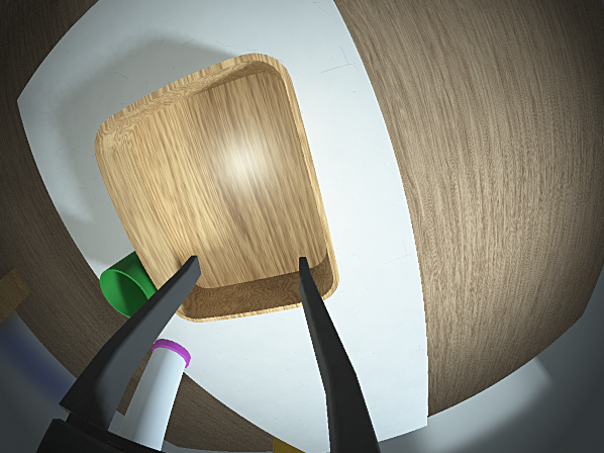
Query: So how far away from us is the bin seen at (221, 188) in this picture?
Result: 12.2 in
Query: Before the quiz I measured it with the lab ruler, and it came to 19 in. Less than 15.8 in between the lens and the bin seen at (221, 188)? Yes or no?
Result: no
